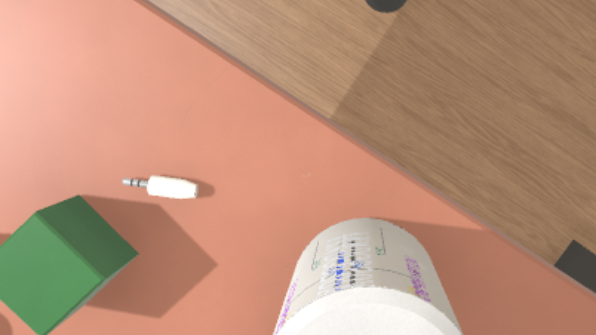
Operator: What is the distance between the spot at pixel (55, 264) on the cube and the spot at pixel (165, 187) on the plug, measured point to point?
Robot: About 5.9 centimetres apart.
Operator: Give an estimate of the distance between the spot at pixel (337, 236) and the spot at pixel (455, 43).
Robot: Just about 89.8 centimetres.
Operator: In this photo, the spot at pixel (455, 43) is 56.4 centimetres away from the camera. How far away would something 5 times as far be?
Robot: Going by the figure you gave, it's 282 centimetres.
